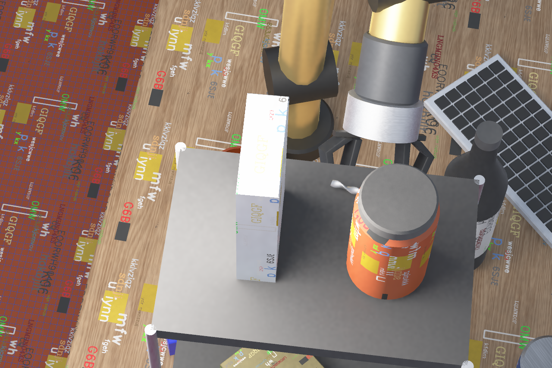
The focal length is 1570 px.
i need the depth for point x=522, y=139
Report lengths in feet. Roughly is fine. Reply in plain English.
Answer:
Around 7 feet.
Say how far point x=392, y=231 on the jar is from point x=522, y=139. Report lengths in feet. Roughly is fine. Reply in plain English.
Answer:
Estimated: 3 feet.
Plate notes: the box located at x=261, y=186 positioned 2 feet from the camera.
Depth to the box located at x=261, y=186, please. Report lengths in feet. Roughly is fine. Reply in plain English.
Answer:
Based on your figure, 2 feet.
